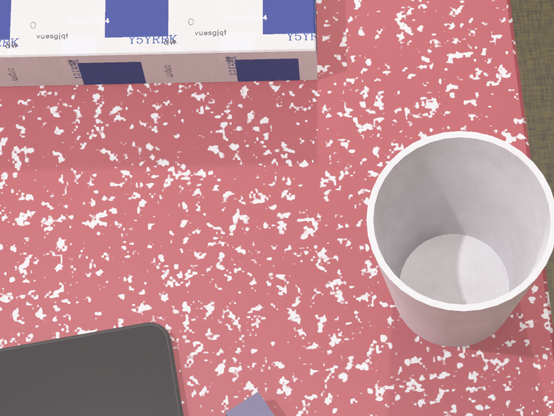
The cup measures 8.5 centimeters across.
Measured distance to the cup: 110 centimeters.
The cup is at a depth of 110 centimeters.
